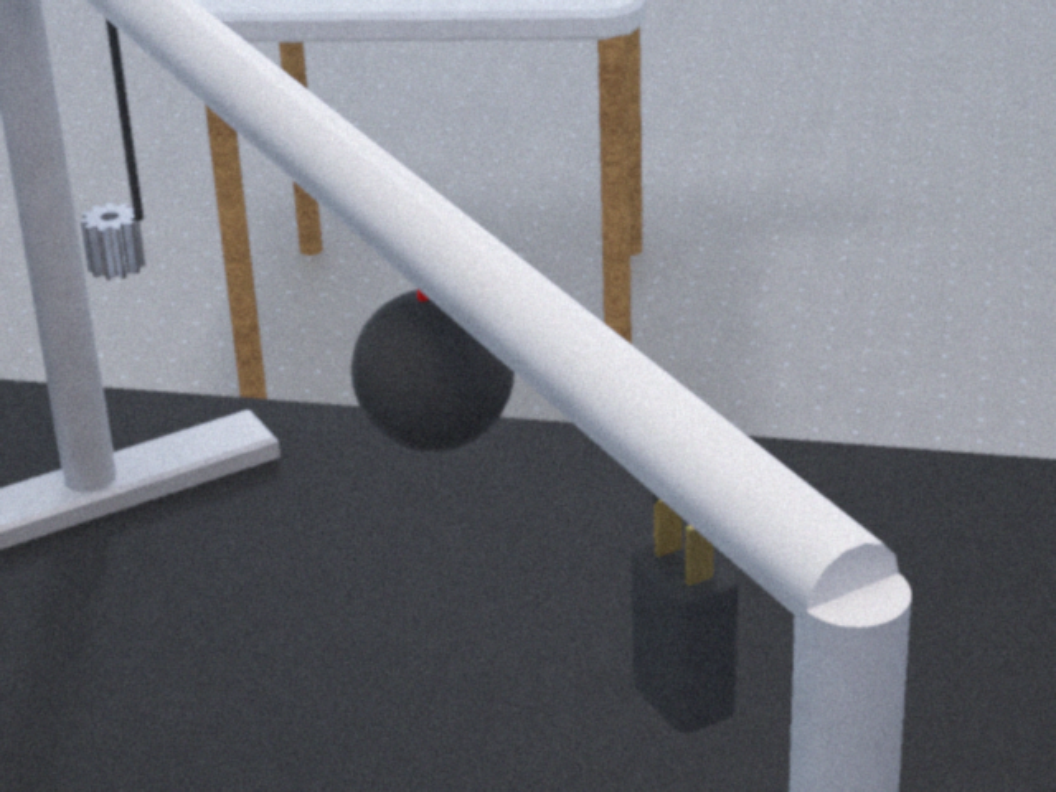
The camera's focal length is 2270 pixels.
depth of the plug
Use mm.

495 millimeters

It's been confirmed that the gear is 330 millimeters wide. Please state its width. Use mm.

Roughly 19 millimeters. The 330 millimeters figure must have the wrong number or unit.

